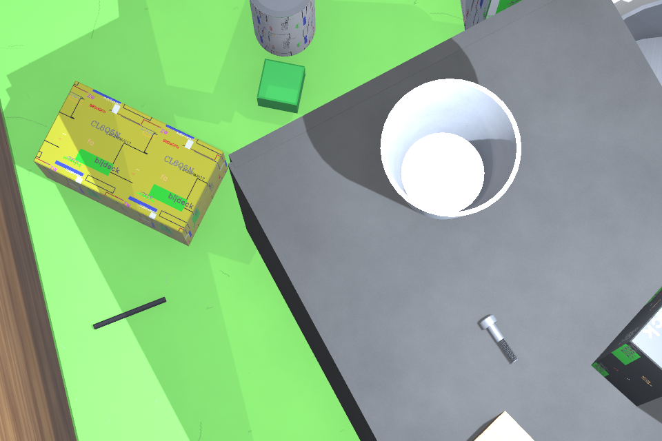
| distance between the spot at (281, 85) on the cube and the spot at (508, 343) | 0.39m |
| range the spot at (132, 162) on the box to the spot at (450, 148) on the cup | 0.33m |
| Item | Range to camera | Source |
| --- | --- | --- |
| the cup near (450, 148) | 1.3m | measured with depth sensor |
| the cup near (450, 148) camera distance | 1.3m |
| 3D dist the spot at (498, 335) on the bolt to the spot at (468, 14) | 0.39m |
